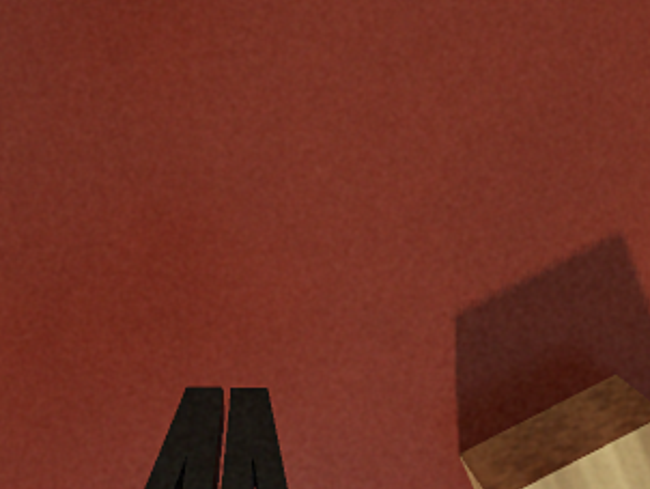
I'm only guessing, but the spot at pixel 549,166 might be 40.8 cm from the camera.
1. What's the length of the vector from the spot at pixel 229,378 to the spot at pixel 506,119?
Straight line: 7.2 cm.
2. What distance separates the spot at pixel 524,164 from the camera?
I'd estimate 19.1 cm.
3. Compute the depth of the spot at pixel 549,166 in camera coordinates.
Roughly 19.2 cm from the viewpoint.
